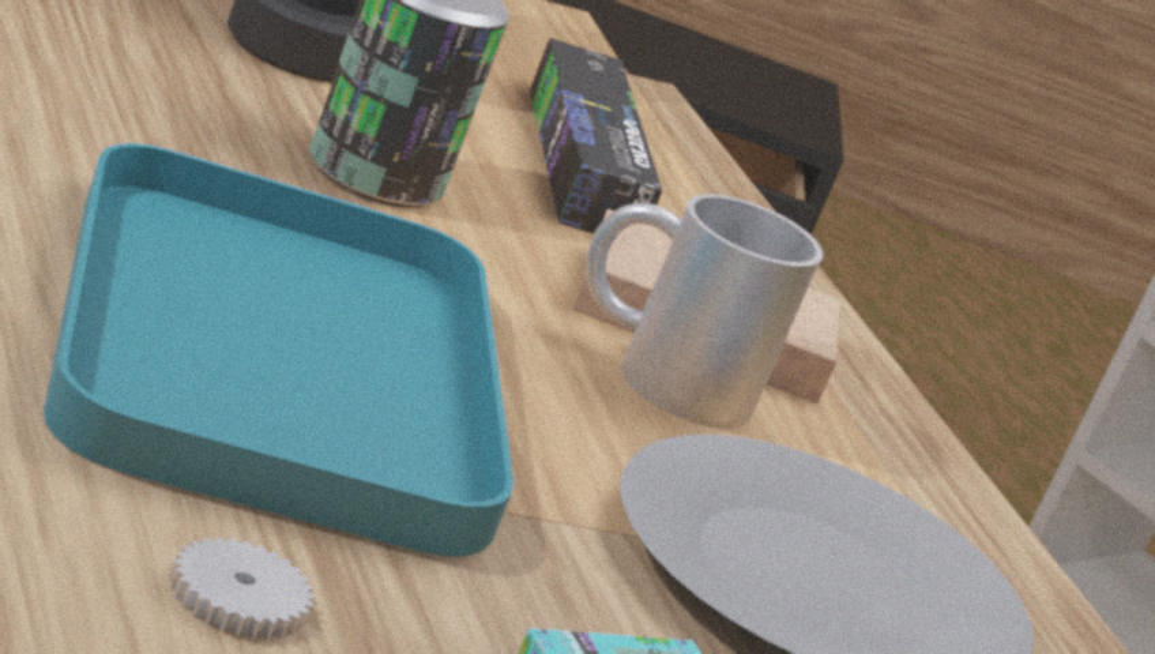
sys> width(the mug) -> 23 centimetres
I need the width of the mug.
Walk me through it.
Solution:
True size = 23.0 cm (given)
Answer: 23.0 cm
